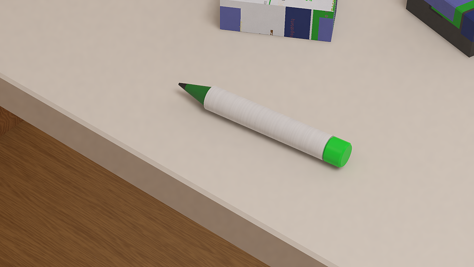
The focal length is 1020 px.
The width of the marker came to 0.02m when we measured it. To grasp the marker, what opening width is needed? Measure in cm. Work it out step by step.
Actual size = 2.0 cm (as stated)
No estimate is needed, so the answer is 2.0 cm.
